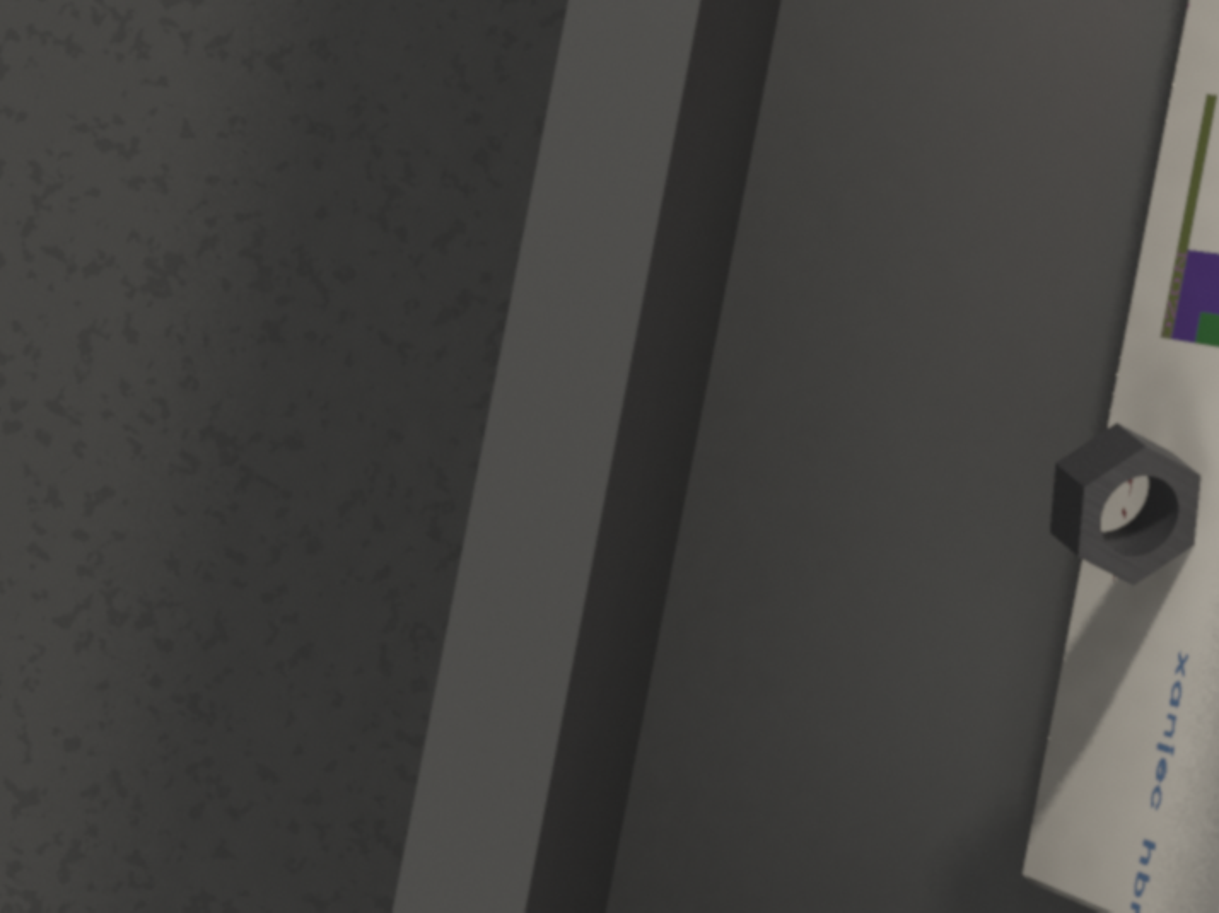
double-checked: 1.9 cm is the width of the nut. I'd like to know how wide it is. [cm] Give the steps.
Actual span ≈ 1.9 cm (given)
Answer: 1.9 cm
